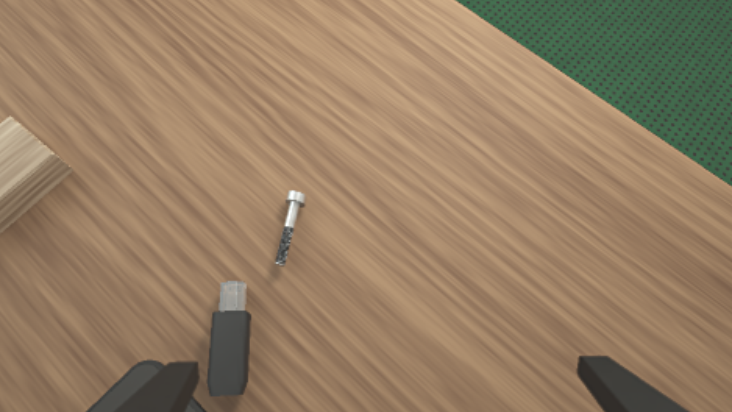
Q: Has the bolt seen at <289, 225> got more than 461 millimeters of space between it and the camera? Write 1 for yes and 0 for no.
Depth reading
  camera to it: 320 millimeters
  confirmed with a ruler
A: 0
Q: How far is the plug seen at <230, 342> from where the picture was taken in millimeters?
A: 282
